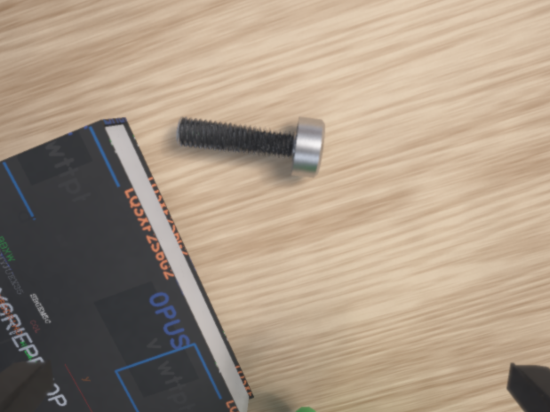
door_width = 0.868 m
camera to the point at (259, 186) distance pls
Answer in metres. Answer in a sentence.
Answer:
The point at (259, 186) is at a depth of 0.182 m.
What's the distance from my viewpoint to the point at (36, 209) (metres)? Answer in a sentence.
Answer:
Along the camera's viewing axis, the point at (36, 209) is 0.16 m out.
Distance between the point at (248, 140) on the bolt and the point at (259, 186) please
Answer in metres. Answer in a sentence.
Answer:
A string stretched from the point at (248, 140) on the bolt to the point at (259, 186) would measure 0.026 m.
